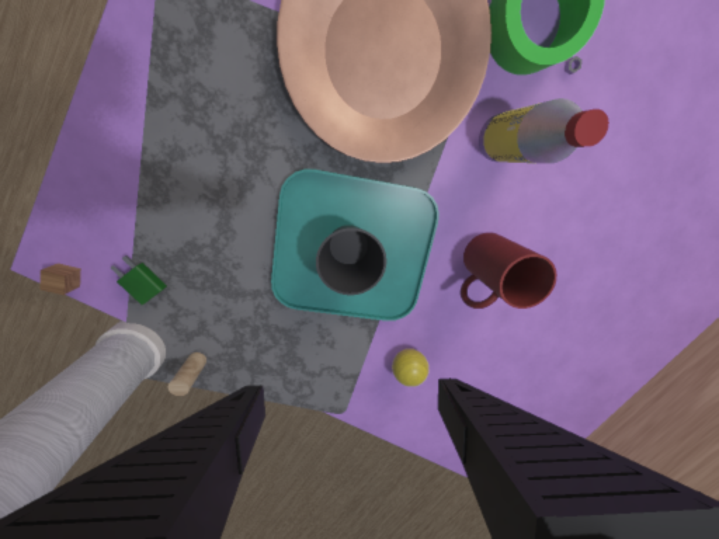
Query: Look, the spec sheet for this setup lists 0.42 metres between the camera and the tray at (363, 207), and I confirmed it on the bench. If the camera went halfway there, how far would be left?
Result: 0.21 metres.
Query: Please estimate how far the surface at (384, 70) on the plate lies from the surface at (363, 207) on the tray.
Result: 0.159 metres.
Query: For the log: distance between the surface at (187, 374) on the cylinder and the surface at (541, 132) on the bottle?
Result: 0.509 metres.
